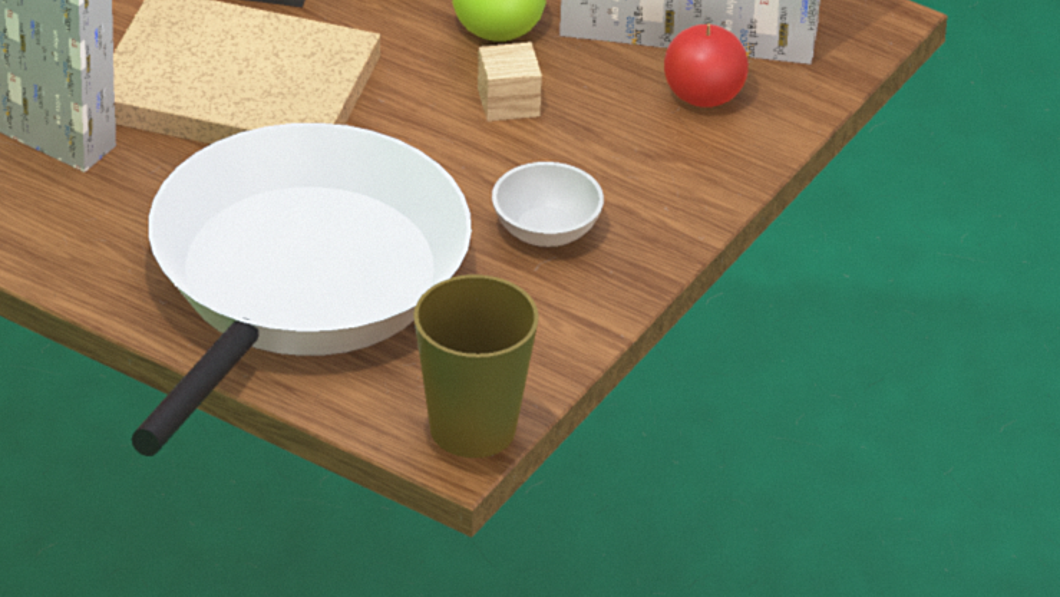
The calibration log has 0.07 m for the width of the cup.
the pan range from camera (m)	3.35
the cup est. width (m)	0.07
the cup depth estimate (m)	3.13
